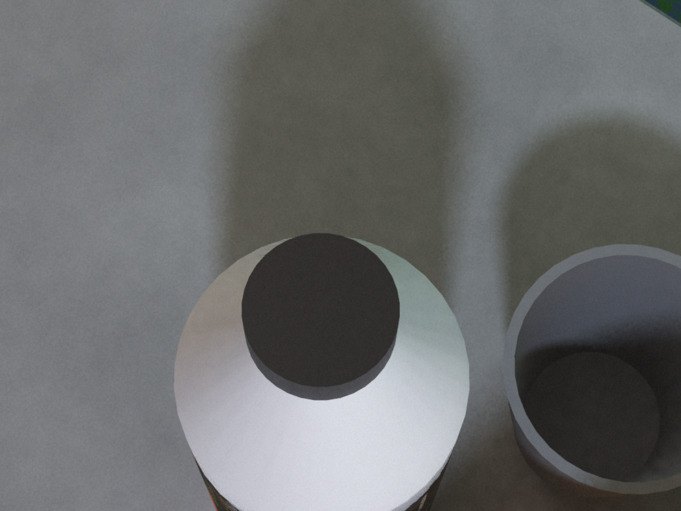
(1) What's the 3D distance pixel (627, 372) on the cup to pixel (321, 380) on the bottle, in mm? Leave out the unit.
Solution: 226
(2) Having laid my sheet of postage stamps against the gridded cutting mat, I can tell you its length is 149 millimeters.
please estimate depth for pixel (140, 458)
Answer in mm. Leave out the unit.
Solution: 553
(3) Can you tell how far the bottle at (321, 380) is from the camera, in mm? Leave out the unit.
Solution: 349
